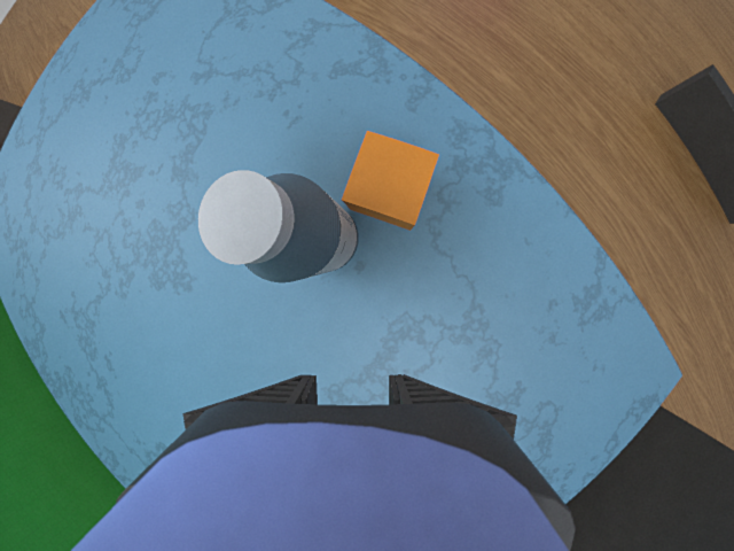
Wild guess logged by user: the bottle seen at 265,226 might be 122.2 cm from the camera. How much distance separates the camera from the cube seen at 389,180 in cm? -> ~19.7cm.
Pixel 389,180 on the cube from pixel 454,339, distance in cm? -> ~12.5cm.
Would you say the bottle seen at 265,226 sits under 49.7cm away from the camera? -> Yes.
